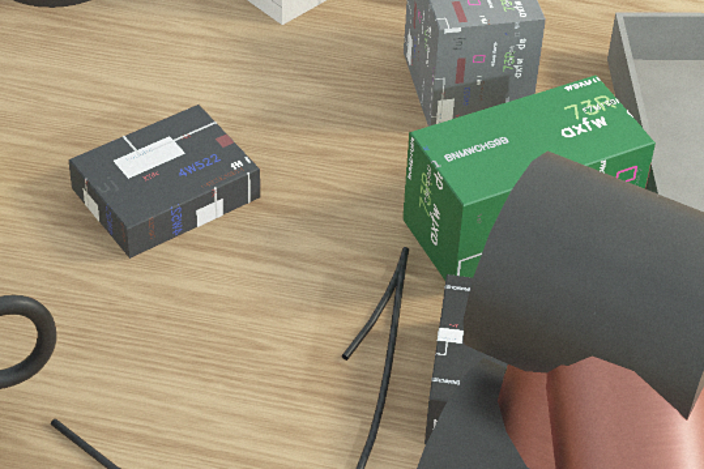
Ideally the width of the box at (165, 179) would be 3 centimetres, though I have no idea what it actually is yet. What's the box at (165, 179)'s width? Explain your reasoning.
Distance ≈ 97.8 cm
Endpoints: (92, 212), (236, 145)
Apparent span = √((236 - 92)² + (212 - 145)²) = 159 px
Focal length ≈ 1640 px
True span = distance × apparent span / focal length = 97.8 × 159 / 1640 = 9.5 cm
